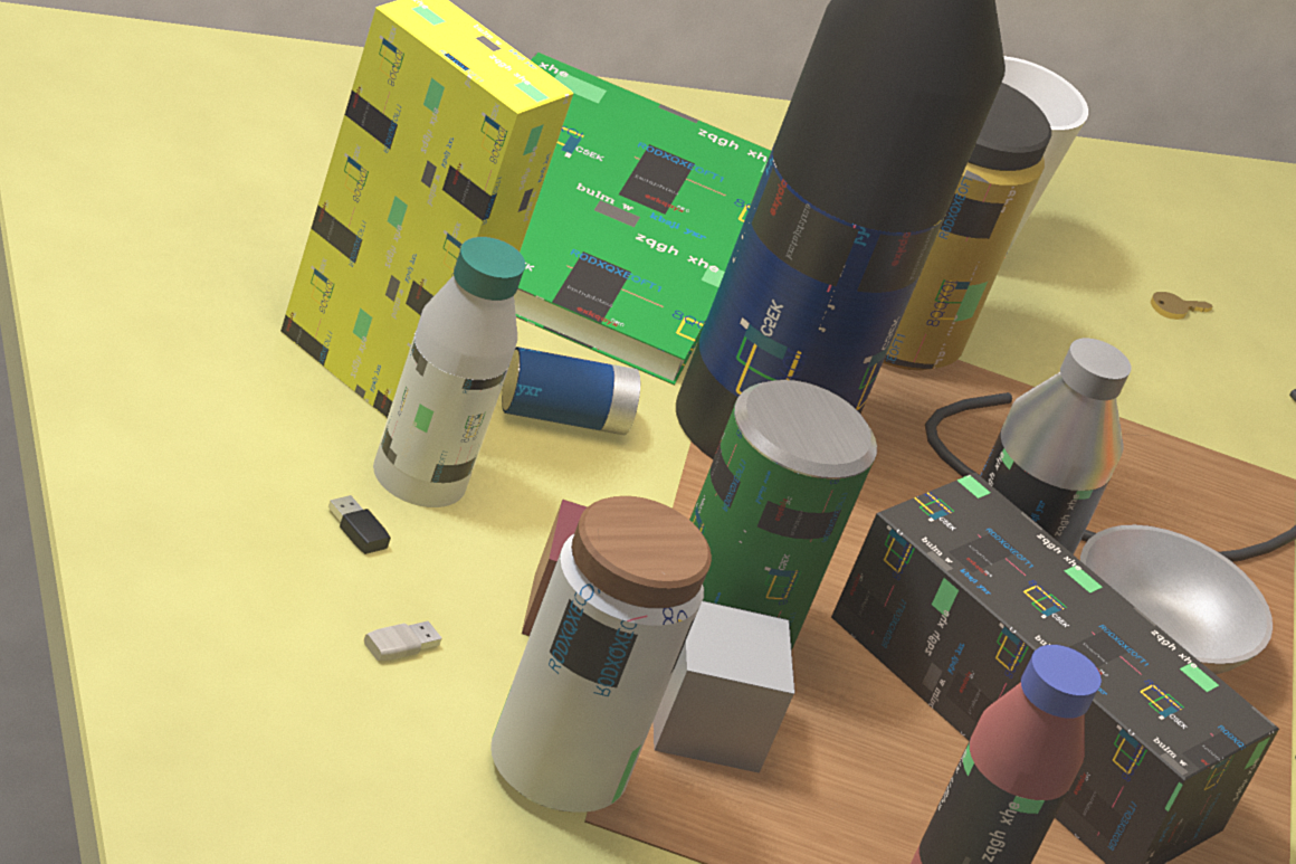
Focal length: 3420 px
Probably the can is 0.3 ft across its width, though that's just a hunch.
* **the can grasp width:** 0.2 ft
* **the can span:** 0.3 ft
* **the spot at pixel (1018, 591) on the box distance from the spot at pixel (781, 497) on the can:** 0.4 ft
